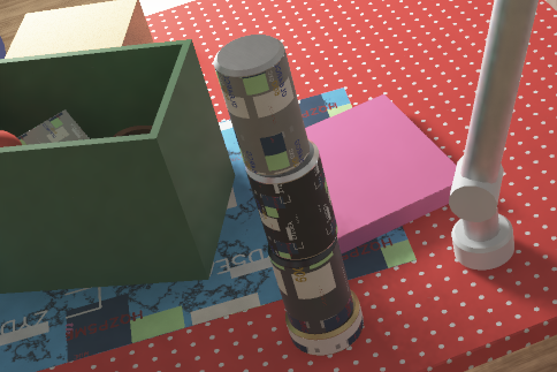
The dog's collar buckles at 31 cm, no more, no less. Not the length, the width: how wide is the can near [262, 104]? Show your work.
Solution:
Depth ≈ 96.4 cm
Edge pixels: (229, 113), (296, 96)
Size in pixels = √((296 - 229)² + (113 - 96)²) = 69 px
Focal length ≈ 1050 px
True size = depth × size in pixels / focal length = 96.4 × 69 / 1050 = 6.3 cm
